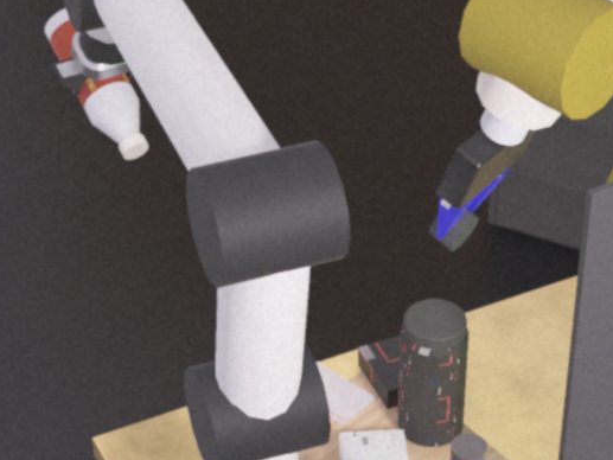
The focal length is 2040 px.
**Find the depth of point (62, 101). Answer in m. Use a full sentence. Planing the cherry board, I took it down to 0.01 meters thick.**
Relative to the camera, point (62, 101) sits at a depth of 3.77 meters.

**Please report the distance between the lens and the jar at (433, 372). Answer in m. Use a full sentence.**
The depth of the jar at (433, 372) is 2.03 meters.

